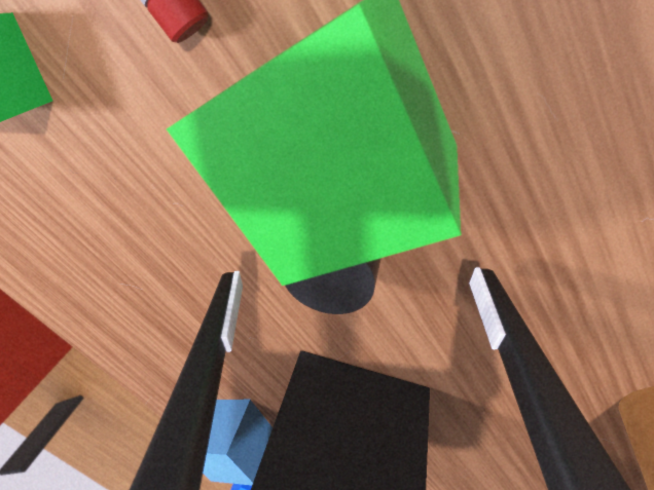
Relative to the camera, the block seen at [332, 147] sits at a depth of 8 centimeters.
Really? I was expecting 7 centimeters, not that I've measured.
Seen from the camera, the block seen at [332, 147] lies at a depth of 8 centimeters.
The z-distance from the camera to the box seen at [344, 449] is 17 centimeters.
